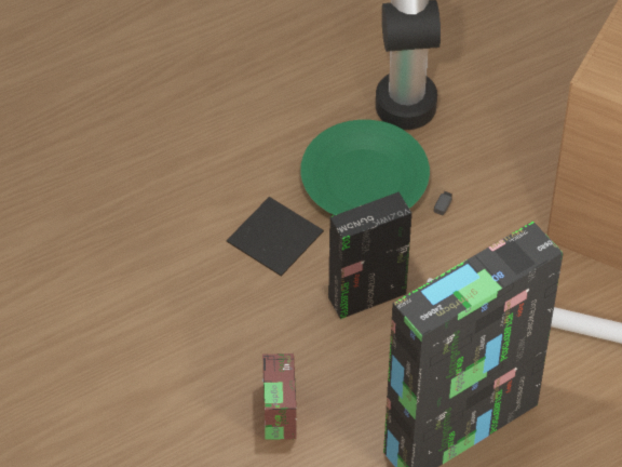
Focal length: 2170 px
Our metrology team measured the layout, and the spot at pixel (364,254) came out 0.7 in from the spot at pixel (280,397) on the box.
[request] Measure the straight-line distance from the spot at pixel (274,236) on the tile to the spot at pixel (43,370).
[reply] 1.2ft.
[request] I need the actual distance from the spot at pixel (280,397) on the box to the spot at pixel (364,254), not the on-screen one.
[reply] About 0.7ft, going by the photo. Is 0.7 in a typo?
